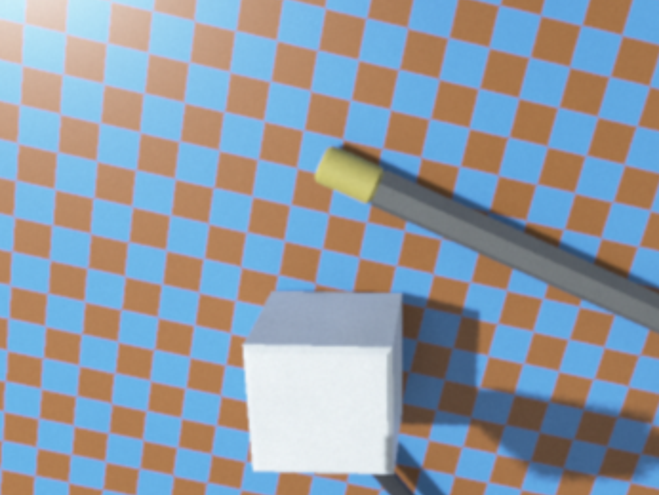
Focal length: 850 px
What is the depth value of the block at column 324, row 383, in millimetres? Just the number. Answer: 189
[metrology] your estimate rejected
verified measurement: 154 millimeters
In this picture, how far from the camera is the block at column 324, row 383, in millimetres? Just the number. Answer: 154
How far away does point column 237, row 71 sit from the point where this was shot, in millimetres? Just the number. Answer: 164
